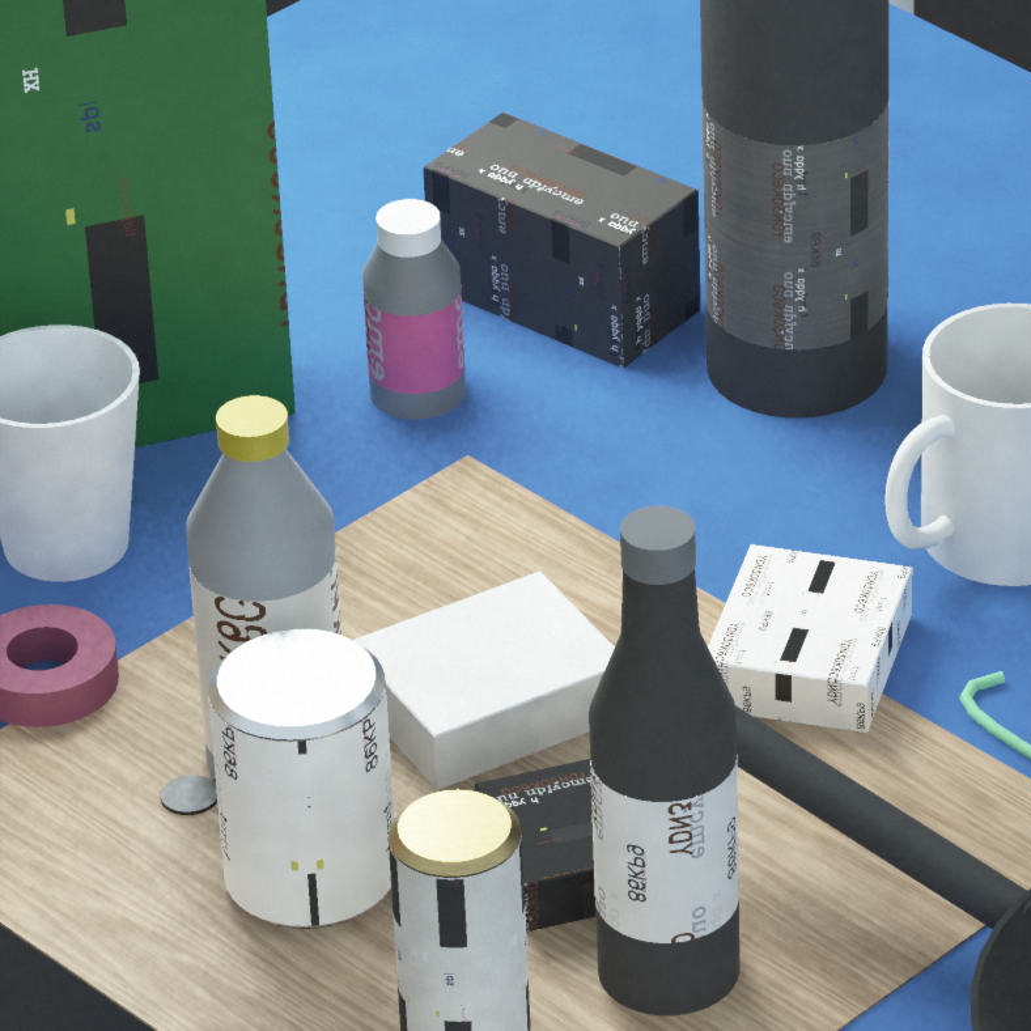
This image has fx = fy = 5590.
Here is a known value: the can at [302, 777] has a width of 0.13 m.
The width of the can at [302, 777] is 0.13 m.
